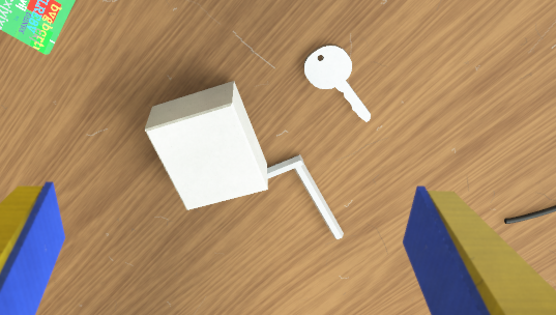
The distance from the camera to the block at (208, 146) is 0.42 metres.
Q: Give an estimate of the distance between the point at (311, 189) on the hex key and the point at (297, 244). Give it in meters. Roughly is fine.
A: 0.08 metres
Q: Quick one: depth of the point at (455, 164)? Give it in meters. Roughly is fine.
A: 0.49 metres
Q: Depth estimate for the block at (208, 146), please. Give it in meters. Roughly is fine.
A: 0.42 metres
